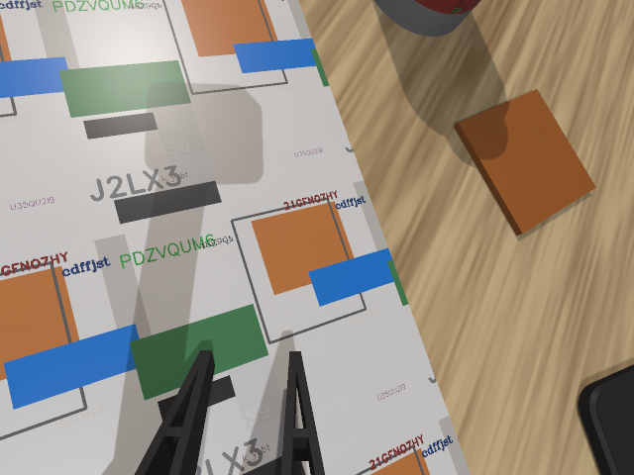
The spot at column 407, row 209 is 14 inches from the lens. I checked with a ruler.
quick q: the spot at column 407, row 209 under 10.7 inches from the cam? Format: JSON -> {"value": false}
